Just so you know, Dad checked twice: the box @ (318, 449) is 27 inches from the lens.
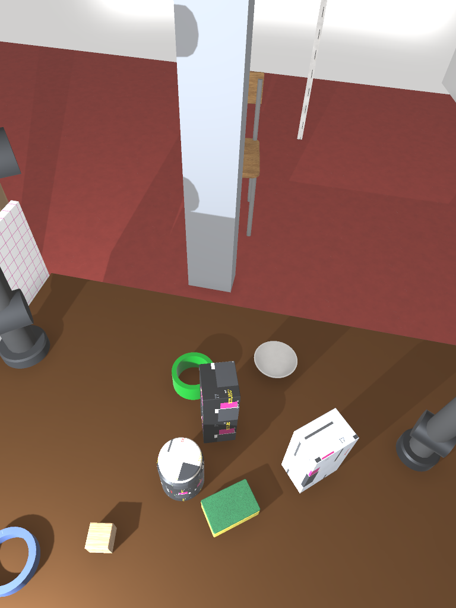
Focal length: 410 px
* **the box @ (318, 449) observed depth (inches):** 27
